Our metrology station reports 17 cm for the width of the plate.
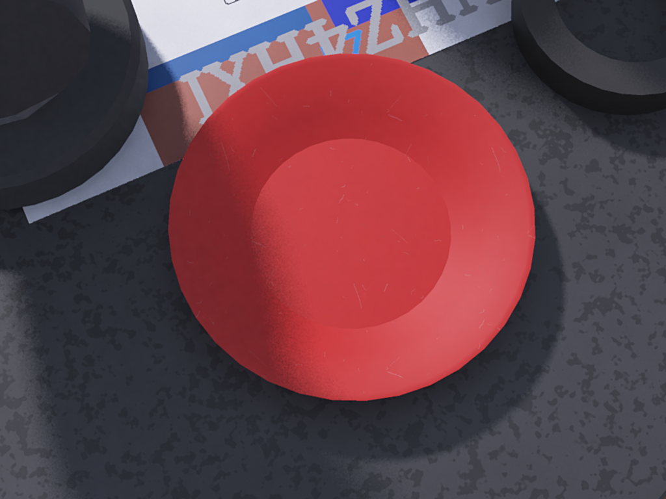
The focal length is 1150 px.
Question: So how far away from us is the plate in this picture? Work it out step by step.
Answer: Actual size = 17.0 cm, as given
Endpoints: (168, 222), (534, 231)
Size in the image = sqrt((534 - 168)^2 + (231 - 222)^2) = 366 px
Depth = focal length * actual size / size in the image = 1150 * 17.0 / 366 = 53.4 cm
